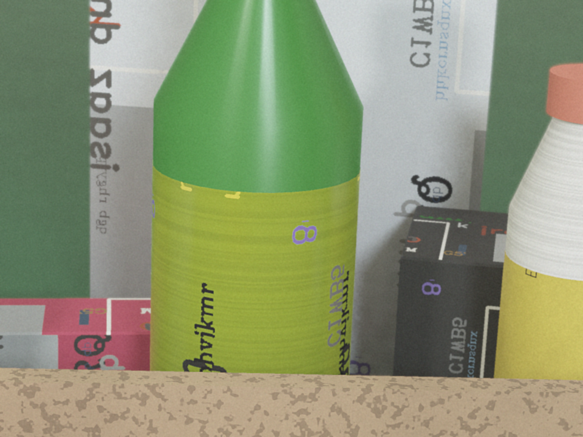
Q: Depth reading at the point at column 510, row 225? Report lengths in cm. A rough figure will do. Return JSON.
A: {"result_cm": 47}
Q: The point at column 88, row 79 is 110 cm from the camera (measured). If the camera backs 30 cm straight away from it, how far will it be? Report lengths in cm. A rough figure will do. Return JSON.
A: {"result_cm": 140}
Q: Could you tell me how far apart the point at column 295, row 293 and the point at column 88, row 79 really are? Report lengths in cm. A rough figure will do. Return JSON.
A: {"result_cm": 69}
